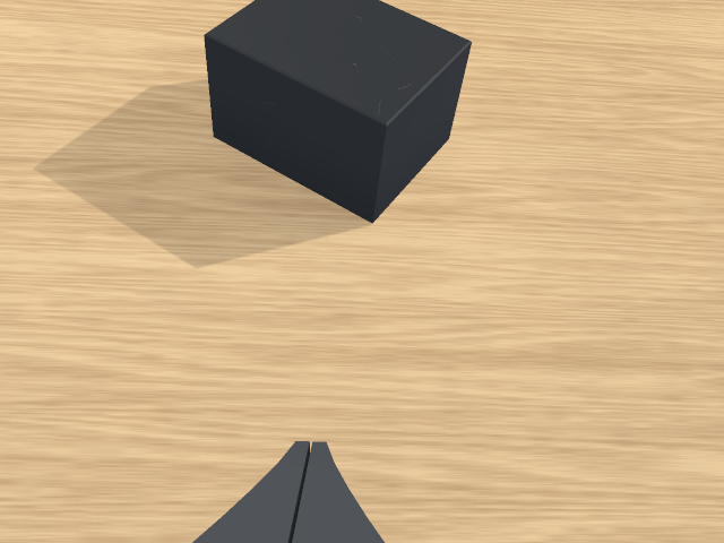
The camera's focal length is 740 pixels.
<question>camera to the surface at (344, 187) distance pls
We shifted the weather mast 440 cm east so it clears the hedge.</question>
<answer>33.4 cm</answer>
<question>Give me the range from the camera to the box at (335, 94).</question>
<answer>30.2 cm</answer>
